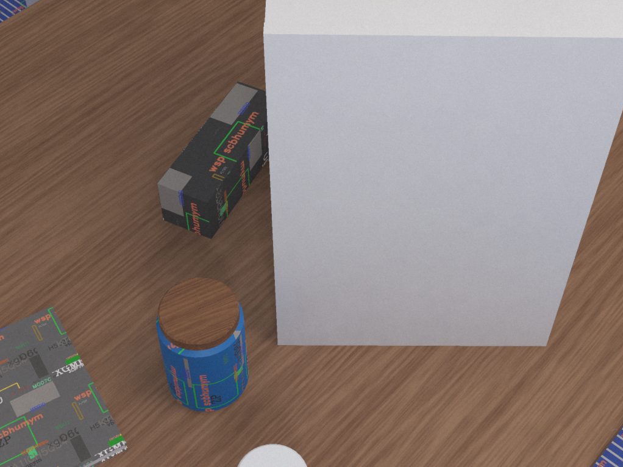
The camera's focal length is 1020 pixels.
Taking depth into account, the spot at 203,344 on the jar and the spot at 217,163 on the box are 302 mm apart.
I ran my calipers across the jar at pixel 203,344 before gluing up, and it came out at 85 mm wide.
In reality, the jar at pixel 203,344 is 85 mm wide.
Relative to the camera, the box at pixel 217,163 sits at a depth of 1237 mm.
